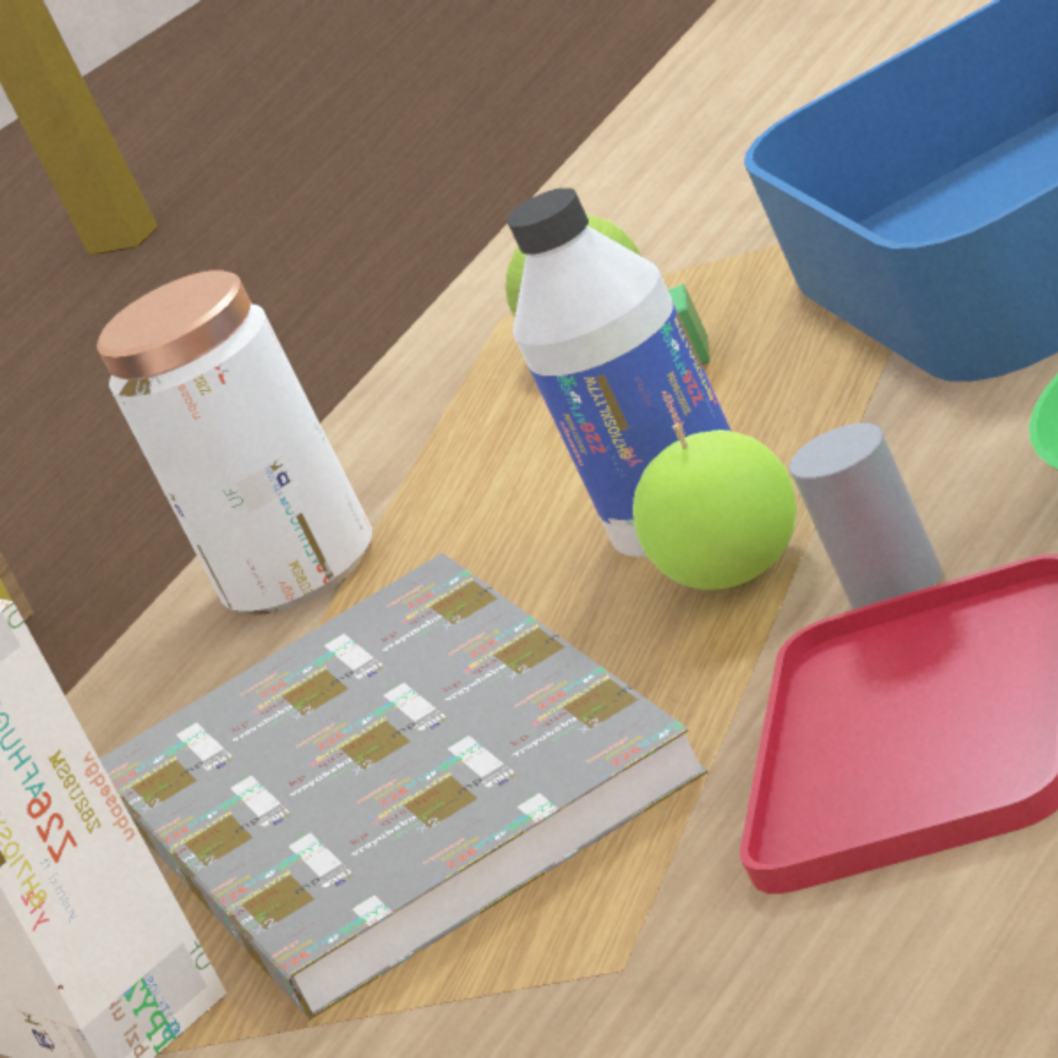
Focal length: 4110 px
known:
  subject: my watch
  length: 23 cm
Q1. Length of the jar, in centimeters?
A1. 15

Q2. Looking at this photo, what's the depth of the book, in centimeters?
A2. 155

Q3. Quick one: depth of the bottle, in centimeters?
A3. 162

